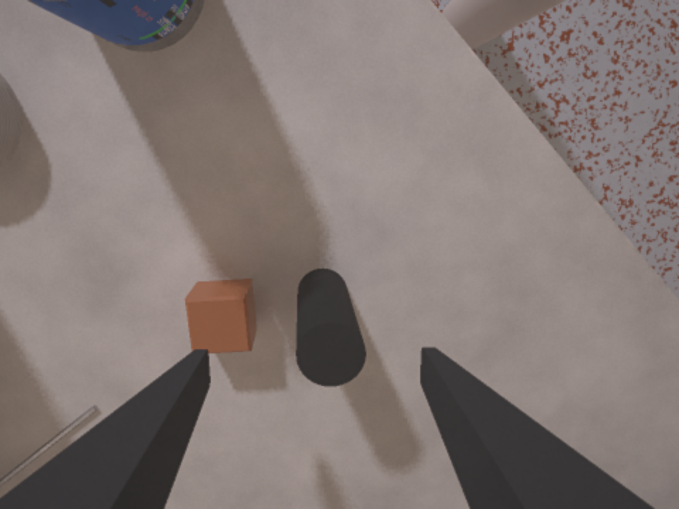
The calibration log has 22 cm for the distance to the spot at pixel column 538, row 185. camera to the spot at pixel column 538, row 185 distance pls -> 22 cm
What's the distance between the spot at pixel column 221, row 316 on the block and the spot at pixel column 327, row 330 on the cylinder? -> 6.1 cm
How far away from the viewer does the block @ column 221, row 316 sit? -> 19.5 cm
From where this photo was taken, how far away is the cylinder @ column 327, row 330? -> 15.7 cm
